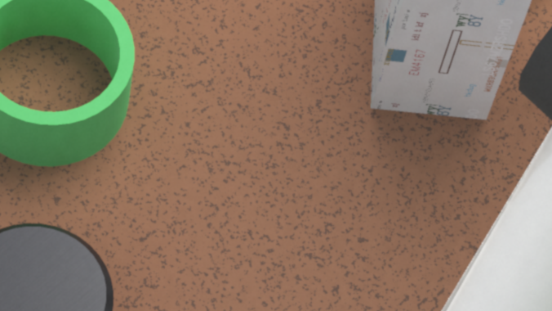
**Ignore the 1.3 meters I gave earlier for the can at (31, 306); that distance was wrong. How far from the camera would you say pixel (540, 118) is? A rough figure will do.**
~1.5 meters.

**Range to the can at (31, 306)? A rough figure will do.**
~1.4 meters.

